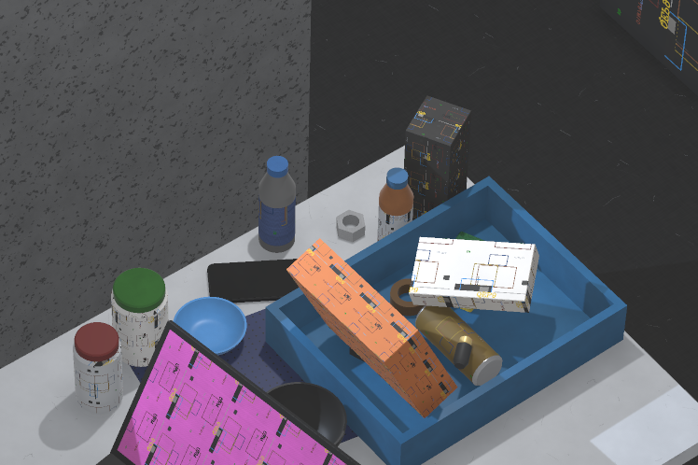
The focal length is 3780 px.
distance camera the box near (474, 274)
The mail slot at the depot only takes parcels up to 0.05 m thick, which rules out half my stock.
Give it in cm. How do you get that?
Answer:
Real size ≈ 9.5 cm
Edge pixels: (471, 308), (476, 241)
Size in the image = √((476 − 471)² + (308 − 241)²) = 67 px
Depth = focal length × real size ÷ size in the image = 3780 × 9.5 ÷ 67 = 536.0 cm
